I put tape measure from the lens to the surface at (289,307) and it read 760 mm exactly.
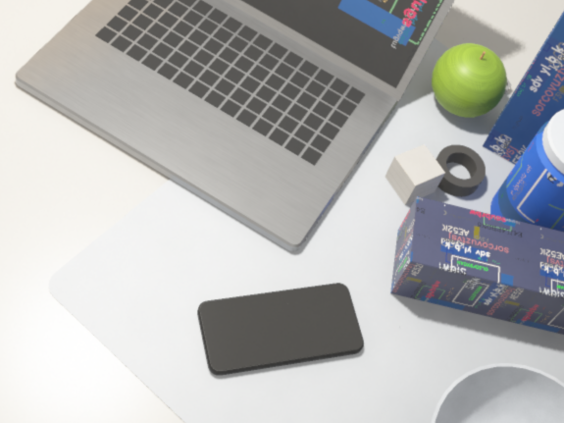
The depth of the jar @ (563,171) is 739 mm.
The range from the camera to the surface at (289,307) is 760 mm.
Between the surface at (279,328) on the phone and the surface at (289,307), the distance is 20 mm.
